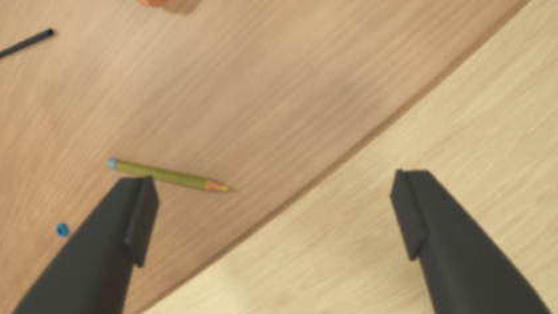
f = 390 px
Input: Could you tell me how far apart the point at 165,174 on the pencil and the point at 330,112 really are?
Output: 0.1 m
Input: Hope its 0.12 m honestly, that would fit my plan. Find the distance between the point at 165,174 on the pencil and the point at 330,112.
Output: 0.1 m
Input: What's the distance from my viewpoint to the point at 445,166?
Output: 0.79 m
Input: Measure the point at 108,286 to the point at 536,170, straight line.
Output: 0.88 m
